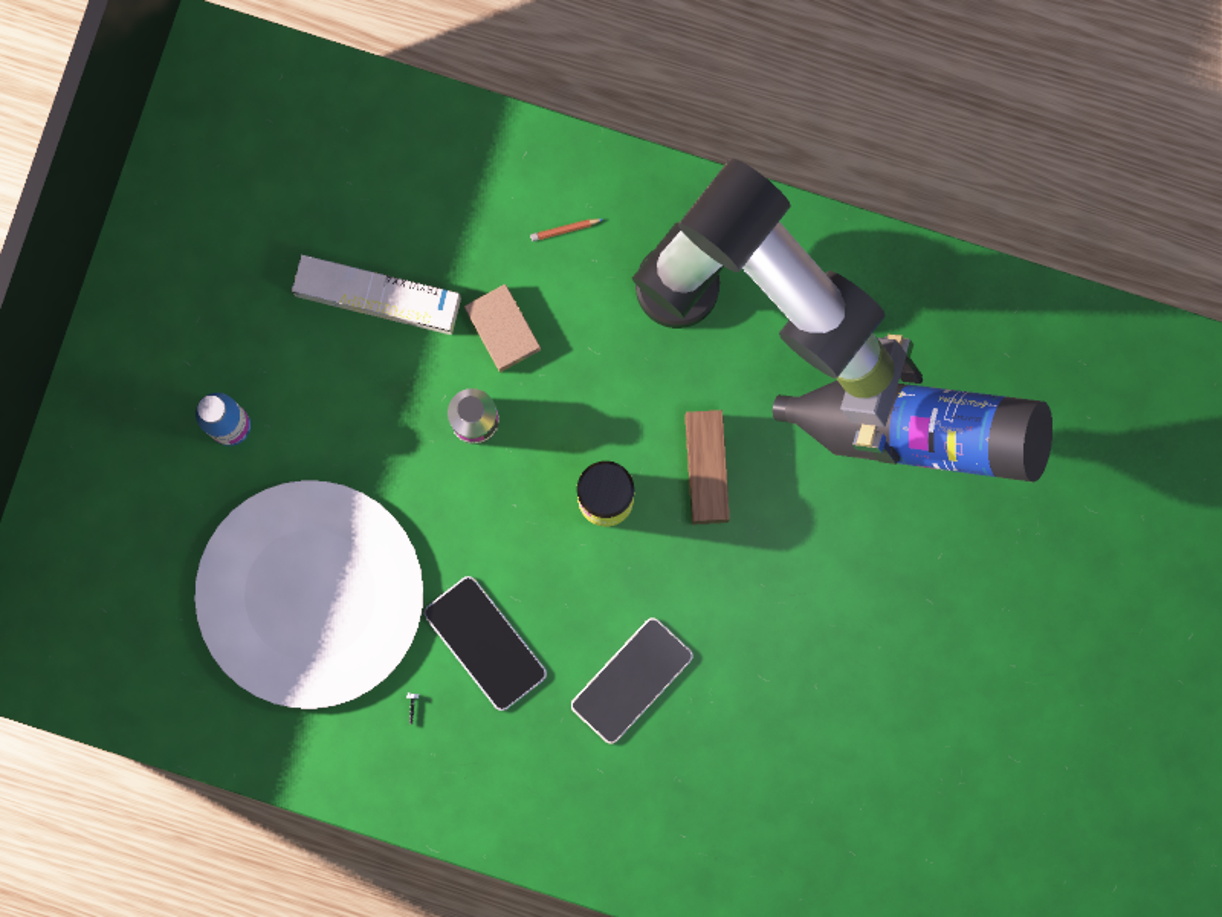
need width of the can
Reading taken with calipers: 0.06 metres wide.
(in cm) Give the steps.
Physical span = 6.0 cm, as given
Answer: 6.0 cm
